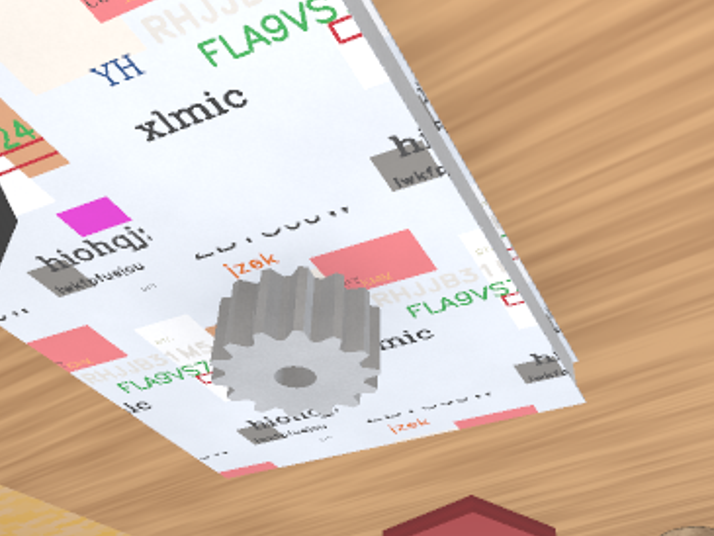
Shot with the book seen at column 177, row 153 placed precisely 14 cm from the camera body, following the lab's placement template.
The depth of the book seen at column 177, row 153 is 14 cm.
